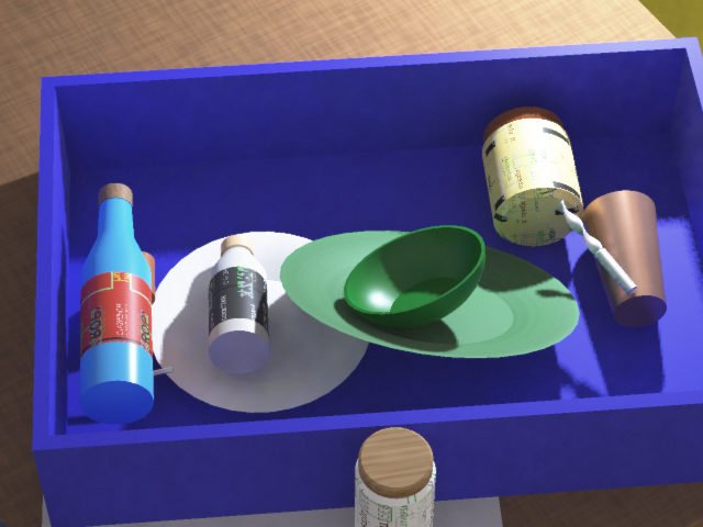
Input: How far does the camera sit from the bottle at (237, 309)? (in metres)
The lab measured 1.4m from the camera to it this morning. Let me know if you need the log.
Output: 1.4
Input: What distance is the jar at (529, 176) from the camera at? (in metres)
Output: 1.5
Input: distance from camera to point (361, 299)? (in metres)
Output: 1.4
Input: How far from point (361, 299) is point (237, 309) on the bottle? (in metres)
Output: 0.1
